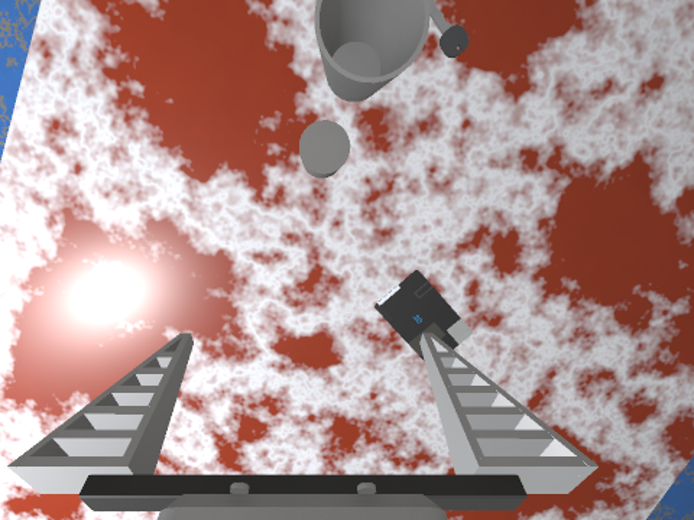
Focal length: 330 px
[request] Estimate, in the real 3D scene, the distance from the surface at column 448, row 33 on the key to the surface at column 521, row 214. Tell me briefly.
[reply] Looks like 16.5 cm.
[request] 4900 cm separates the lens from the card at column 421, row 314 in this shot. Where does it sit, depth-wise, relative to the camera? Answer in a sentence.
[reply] About 32.6 cm, going by the photo. Is 4900 cm a typo?
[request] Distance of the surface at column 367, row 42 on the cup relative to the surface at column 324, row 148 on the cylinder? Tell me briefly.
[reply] roughly 11.1 cm
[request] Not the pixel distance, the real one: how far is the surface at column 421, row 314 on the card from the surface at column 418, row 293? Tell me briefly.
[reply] Roughly 2 cm.
